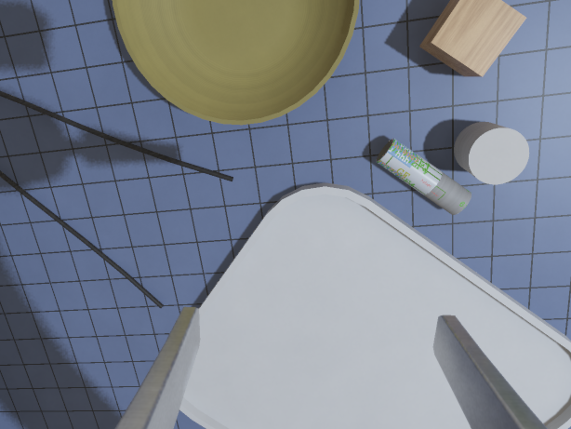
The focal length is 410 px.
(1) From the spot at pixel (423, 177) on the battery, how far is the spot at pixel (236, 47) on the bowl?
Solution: It comes to 16.2 cm.
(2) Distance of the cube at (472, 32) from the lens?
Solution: Approximately 24.4 cm.
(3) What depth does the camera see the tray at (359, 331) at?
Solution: Depth: 35.8 cm.
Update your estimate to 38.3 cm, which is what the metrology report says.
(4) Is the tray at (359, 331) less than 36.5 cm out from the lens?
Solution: No
